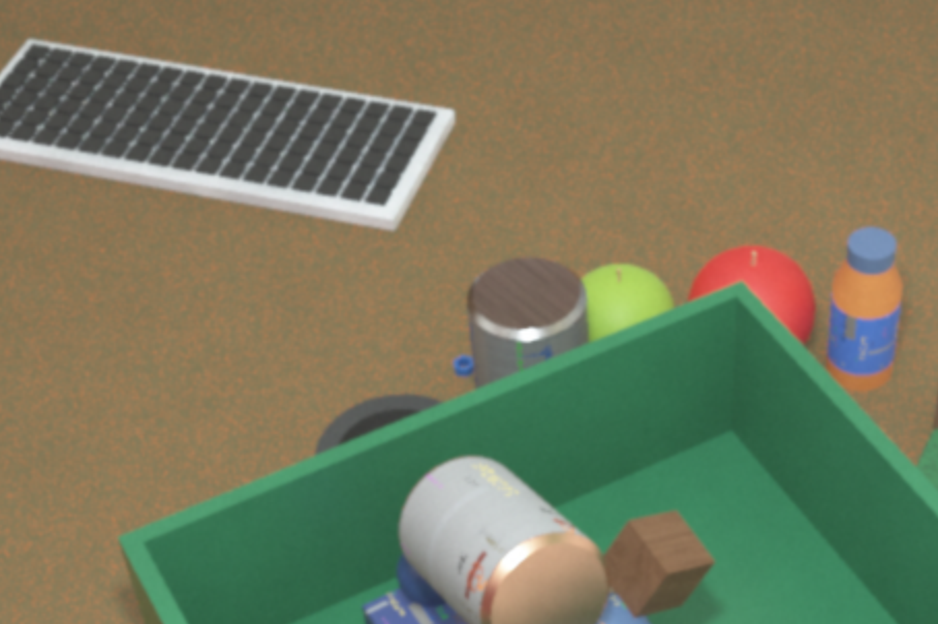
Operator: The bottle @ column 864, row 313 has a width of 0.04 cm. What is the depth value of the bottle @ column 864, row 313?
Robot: It's 1.24 m away.
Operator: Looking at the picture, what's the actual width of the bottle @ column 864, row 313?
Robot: Roughly 0.04 m. The 0.04 cm figure must have the wrong number or unit.
